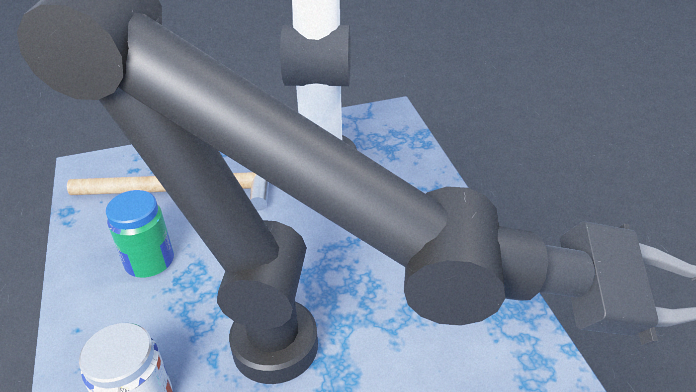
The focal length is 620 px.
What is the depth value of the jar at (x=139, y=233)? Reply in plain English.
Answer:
Measured from the camera, the jar at (x=139, y=233) is 76.7cm away.
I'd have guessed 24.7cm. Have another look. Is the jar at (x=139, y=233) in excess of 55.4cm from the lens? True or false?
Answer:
true
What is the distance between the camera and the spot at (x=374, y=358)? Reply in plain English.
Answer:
The depth of the spot at (x=374, y=358) is 72.3cm.
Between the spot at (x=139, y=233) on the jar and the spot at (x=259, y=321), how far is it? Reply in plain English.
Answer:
The segment joining the spot at (x=139, y=233) on the jar and the spot at (x=259, y=321) has a length of 22.8cm.
